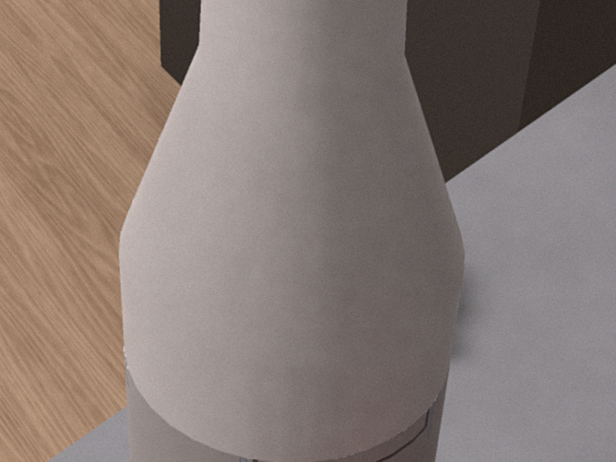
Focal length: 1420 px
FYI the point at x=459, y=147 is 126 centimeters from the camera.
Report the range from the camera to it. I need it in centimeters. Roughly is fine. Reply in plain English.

From what you told me, 126 centimeters.

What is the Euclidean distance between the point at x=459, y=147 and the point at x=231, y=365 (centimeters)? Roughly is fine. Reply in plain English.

It comes to 107 centimeters.

